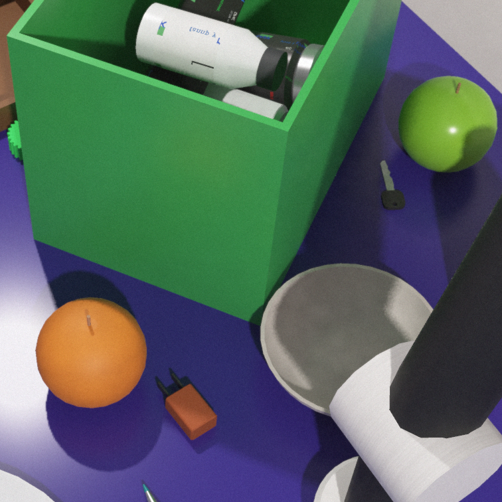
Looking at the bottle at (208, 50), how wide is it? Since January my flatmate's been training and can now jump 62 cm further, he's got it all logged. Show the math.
Distance from the camera ≈ 86.7 cm
Endpoints: (203, 80), (220, 21)
Size in pixels = √((220 - 203)² + (80 - 21)²) = 61 px
Focal length ≈ 1170 px
Actual size = distance from the camera · size in pixels / focal length = 86.7 · 61 / 1170 = 4.5 cm
